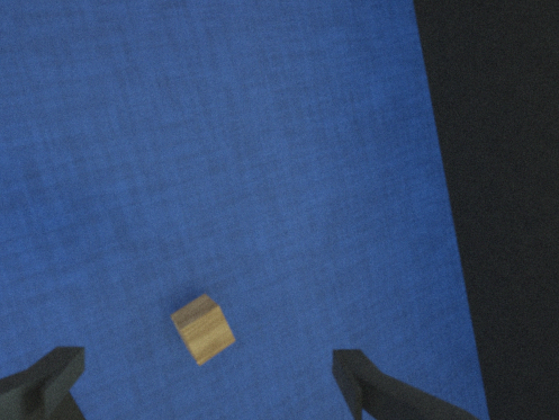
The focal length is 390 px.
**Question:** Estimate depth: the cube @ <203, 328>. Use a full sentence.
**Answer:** The depth of the cube @ <203, 328> is 25.2 centimeters.

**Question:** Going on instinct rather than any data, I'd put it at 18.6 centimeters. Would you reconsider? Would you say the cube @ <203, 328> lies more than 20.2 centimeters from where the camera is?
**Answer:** Yes

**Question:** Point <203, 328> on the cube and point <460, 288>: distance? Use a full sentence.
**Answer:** The vector from point <203, 328> on the cube to point <460, 288> has a length of 27.7 centimeters.

